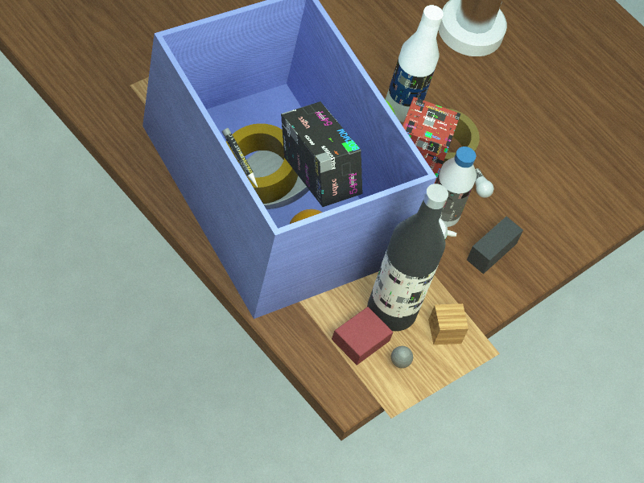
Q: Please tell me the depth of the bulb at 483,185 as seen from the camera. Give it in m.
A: 2.57
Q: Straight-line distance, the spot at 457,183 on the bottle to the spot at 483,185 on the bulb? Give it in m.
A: 0.12
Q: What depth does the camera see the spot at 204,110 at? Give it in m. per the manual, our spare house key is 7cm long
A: 2.31
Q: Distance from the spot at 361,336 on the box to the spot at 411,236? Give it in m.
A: 0.2
